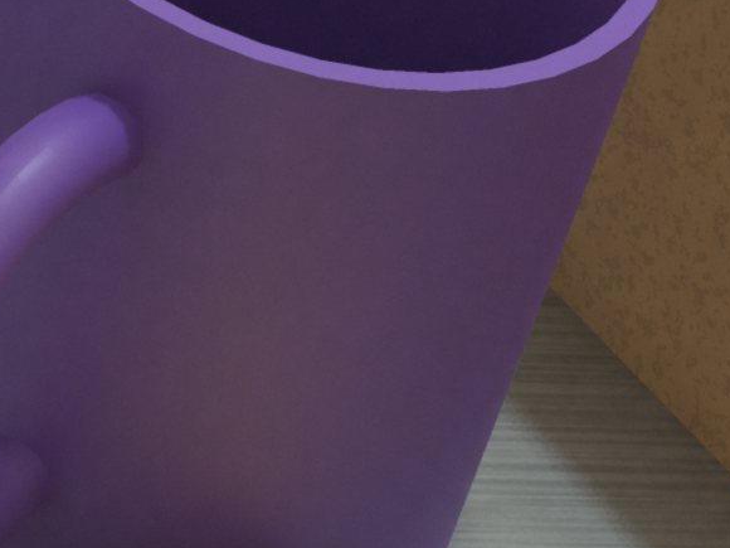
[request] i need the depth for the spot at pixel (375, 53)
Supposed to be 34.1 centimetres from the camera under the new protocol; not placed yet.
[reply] about 45.9 centimetres
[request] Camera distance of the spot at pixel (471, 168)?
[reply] about 38.5 centimetres
